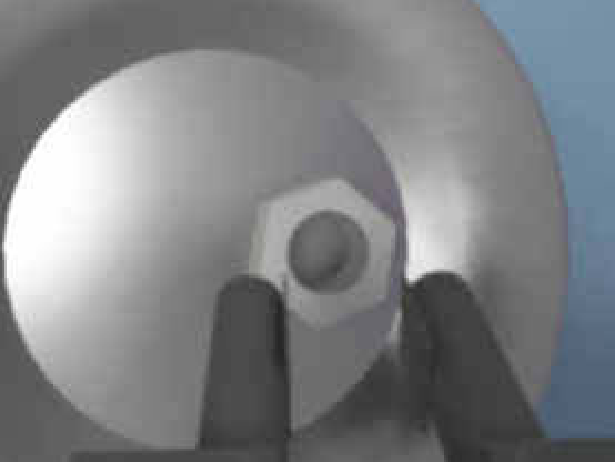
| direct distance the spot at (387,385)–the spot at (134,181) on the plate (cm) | 10.3 |
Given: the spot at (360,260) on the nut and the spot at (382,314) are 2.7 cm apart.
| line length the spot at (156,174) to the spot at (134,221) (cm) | 1.6 |
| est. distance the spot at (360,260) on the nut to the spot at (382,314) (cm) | 2.7 |
